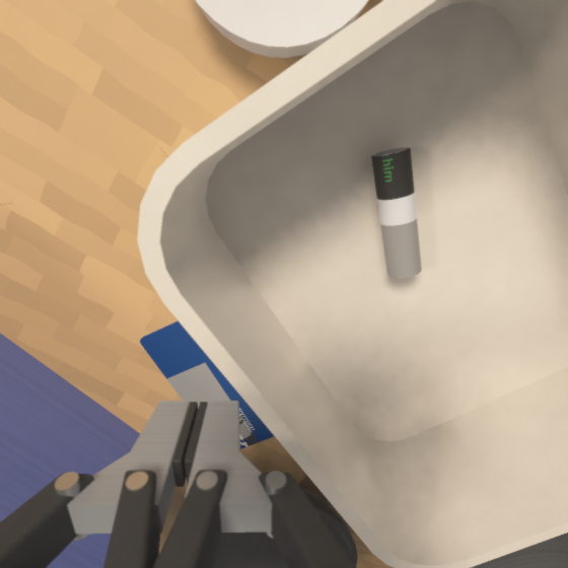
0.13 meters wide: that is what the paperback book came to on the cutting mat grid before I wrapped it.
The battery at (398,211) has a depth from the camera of 0.14 meters.
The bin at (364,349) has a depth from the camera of 0.18 meters.
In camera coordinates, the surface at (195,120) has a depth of 0.14 meters.
